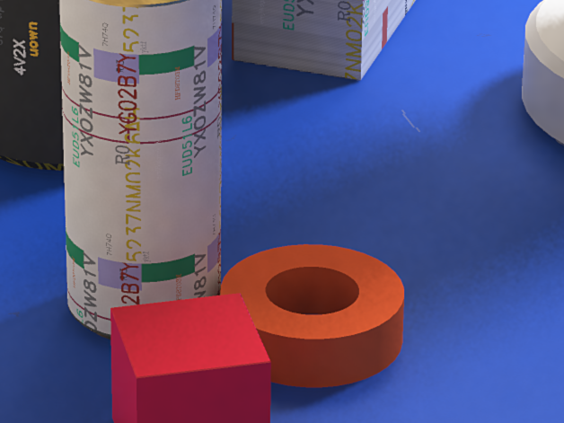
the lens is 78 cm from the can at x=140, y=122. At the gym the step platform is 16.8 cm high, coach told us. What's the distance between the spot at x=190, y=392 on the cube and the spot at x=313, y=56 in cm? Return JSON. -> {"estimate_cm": 23.9}
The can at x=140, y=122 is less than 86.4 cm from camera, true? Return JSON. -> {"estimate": true}
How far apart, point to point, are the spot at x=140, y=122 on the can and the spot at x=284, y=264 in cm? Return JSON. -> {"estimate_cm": 7.1}
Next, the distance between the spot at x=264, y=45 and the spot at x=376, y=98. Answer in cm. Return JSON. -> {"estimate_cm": 4.3}
